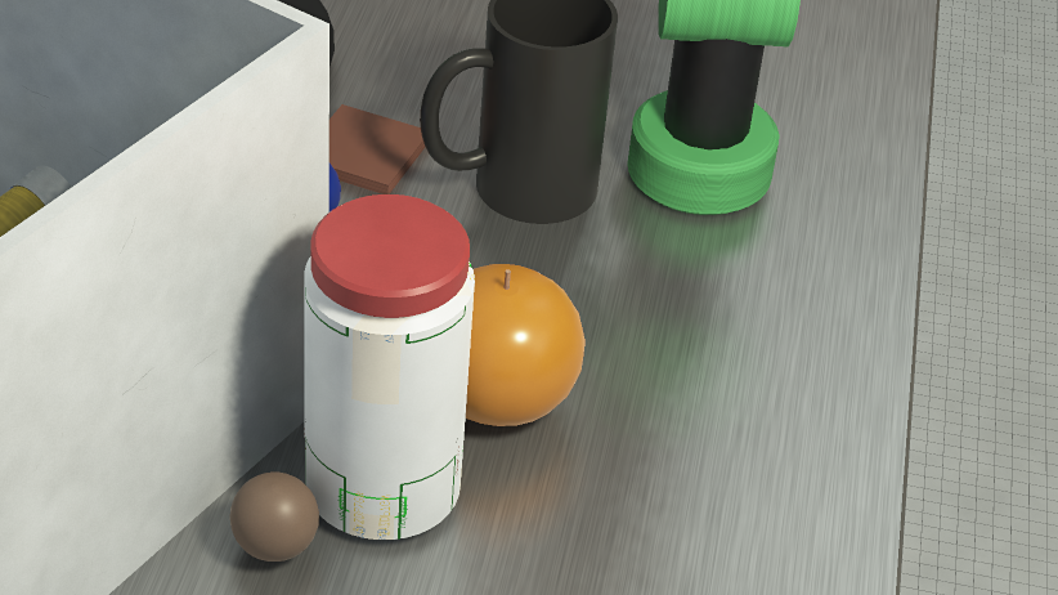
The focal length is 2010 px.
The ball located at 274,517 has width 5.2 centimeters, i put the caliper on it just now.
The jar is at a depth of 112.8 centimeters.
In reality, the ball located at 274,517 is 5.2 centimeters wide.
